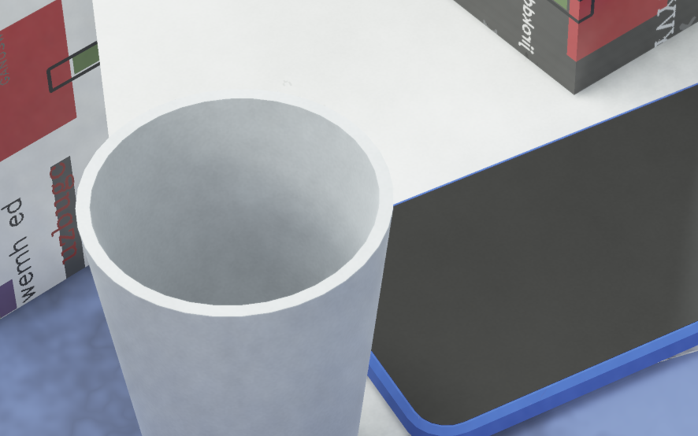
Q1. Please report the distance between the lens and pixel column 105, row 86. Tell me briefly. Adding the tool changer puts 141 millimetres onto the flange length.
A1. Somewhere near 712 millimetres.

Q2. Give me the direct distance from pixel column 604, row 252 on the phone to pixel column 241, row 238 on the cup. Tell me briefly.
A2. 102 millimetres or so.

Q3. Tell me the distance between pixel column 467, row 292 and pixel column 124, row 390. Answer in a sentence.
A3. It's about 87 millimetres.

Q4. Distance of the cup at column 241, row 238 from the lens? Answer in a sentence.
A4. That's 604 millimetres.

